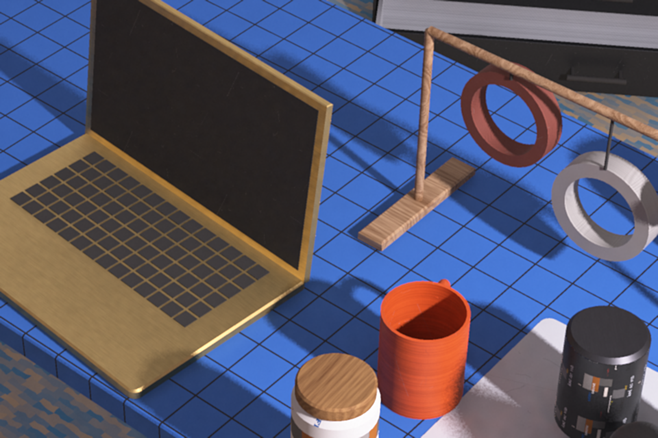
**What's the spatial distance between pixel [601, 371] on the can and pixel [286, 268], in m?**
About 0.36 m

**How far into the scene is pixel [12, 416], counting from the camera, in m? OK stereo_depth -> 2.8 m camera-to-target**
2.8 m

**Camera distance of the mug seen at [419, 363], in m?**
About 1.6 m

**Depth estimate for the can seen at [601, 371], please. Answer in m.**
About 1.57 m

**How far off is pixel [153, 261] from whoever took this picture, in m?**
About 1.78 m

